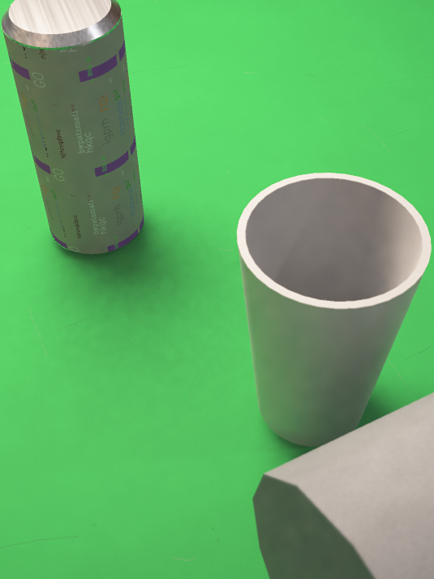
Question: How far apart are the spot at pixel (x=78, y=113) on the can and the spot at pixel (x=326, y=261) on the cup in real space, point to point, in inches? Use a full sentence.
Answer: Measured in 3D, the distance from the spot at pixel (x=78, y=113) on the can to the spot at pixel (x=326, y=261) on the cup is 5.1 inches.

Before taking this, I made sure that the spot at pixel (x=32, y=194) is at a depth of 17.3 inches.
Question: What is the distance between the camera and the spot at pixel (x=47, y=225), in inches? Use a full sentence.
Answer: The depth of the spot at pixel (x=47, y=225) is 16.6 inches.

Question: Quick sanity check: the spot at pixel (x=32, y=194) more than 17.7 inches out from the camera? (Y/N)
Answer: N.

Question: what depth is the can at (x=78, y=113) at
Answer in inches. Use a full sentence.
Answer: The range from the camera to the can at (x=78, y=113) is 13.2 inches.

